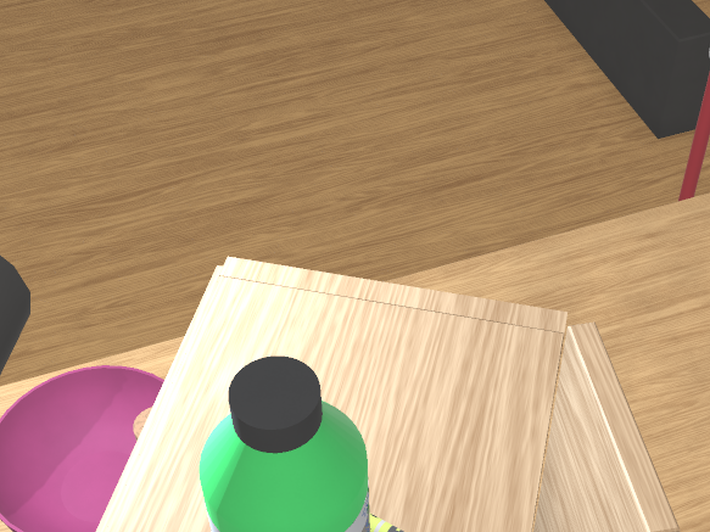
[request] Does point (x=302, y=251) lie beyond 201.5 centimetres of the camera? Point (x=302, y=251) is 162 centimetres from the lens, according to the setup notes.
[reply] No
